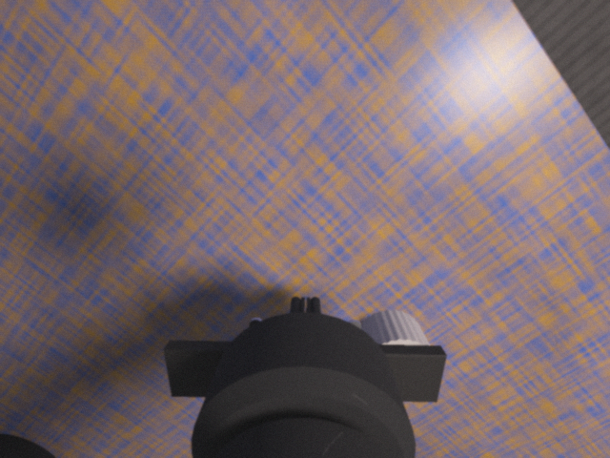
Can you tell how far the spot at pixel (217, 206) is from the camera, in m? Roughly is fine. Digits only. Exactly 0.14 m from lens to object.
0.14
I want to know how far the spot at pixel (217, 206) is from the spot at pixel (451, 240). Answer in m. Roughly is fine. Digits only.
0.12
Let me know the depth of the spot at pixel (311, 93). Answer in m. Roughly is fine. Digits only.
0.12
